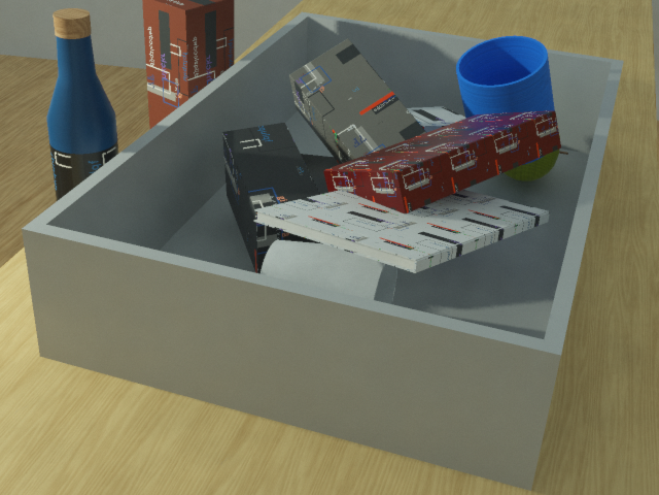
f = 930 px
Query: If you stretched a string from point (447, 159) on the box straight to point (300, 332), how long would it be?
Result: ~211 mm
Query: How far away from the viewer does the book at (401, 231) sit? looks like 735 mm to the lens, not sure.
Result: ~698 mm
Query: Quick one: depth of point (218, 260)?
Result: ~888 mm
